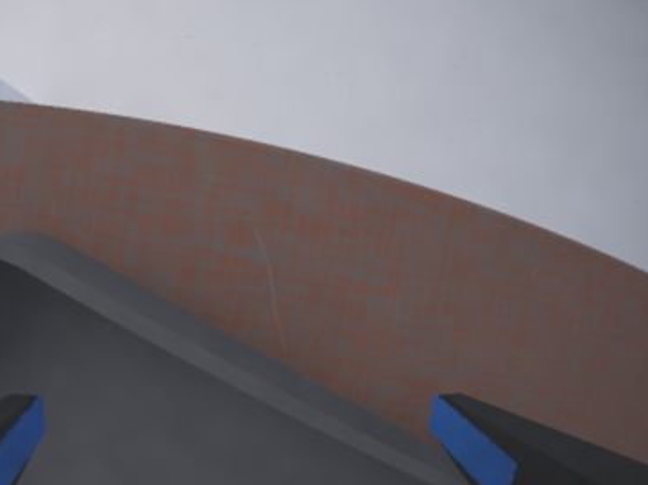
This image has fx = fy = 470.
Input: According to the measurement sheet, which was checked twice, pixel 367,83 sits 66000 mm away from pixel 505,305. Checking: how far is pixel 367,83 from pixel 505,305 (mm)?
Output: I think there's been a mix-up: it looks like 771 mm, not 66000 mm.
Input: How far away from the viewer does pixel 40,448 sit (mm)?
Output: I'd estimate 118 mm.
